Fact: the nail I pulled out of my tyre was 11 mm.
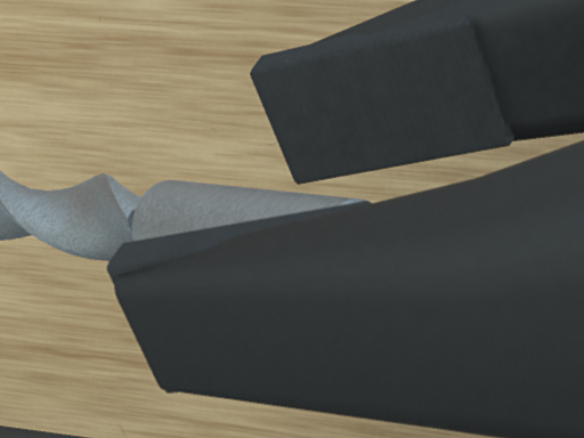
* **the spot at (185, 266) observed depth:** 199 mm.
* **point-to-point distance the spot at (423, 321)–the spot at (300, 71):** 76 mm.
